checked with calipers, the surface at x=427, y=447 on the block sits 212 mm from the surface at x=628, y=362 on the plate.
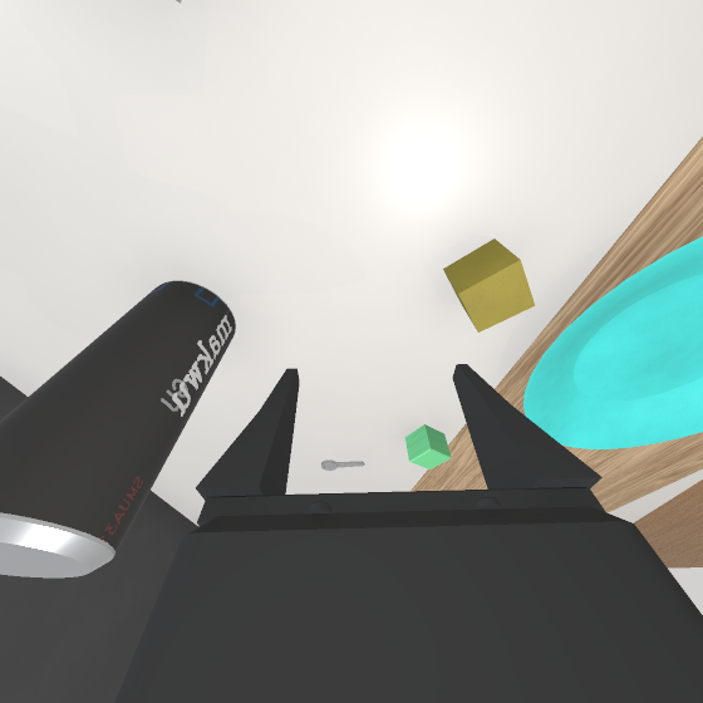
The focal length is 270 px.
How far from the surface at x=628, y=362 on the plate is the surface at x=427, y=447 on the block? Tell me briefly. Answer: The answer is 212 mm.
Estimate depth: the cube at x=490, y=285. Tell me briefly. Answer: Depth: 175 mm.
